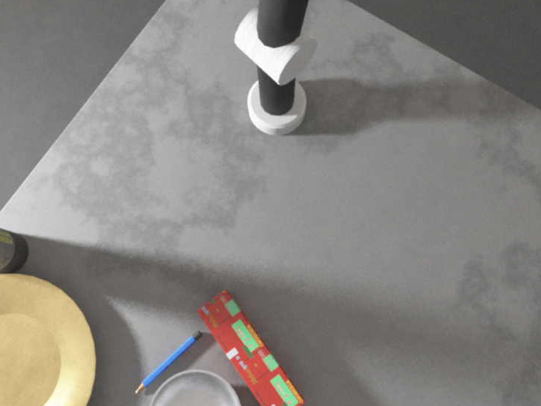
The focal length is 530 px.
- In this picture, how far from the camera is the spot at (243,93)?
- I'd estimate 0.79 metres.
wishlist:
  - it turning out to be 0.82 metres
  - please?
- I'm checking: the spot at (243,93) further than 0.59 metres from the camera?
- yes
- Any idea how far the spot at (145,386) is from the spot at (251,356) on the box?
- Approximately 0.15 metres.
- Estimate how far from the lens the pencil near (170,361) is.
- Somewhere near 0.71 metres.
